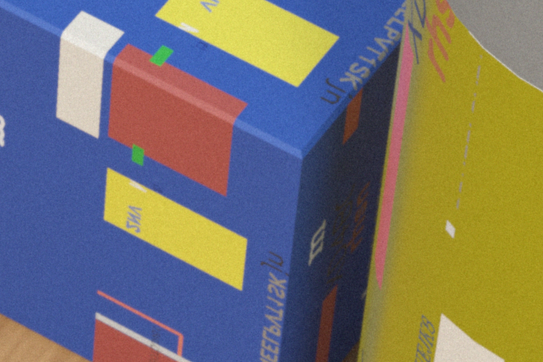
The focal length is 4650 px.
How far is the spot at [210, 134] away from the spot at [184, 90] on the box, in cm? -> 0.8 cm
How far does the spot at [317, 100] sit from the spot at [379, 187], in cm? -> 4 cm
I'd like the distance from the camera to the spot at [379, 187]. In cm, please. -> 74.5 cm
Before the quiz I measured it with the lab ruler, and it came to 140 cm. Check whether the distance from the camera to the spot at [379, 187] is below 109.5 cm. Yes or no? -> no
